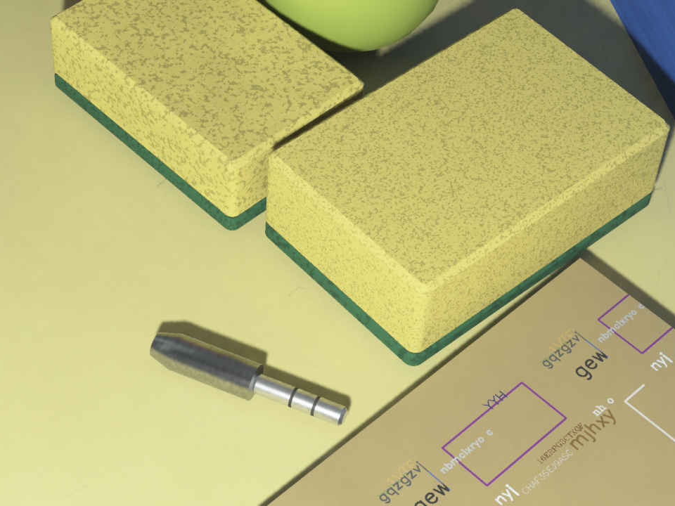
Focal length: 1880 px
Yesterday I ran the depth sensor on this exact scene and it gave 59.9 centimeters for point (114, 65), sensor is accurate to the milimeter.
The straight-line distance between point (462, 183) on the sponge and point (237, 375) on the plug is 8.9 centimeters.
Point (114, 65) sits 59.9 centimeters from the camera.
